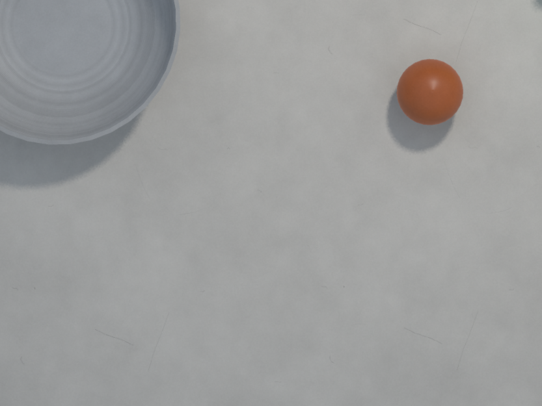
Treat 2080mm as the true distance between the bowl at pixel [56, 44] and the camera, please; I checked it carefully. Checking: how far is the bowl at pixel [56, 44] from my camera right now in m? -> 2.08
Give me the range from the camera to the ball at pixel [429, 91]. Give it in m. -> 2.02
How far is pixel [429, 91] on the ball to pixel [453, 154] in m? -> 0.09
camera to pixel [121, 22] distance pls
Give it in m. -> 2.08
